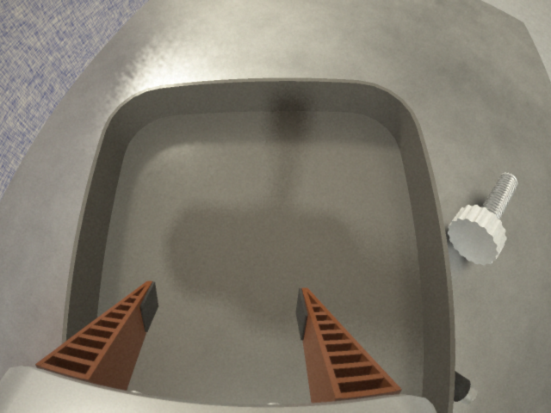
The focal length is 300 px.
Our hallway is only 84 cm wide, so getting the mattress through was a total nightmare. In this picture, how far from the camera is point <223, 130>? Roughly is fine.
I'd say 26 cm.
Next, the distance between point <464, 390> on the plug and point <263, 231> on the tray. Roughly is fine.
About 20 cm, straight-line.
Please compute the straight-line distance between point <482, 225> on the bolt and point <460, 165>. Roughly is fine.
Roughly 9 cm in a straight line.
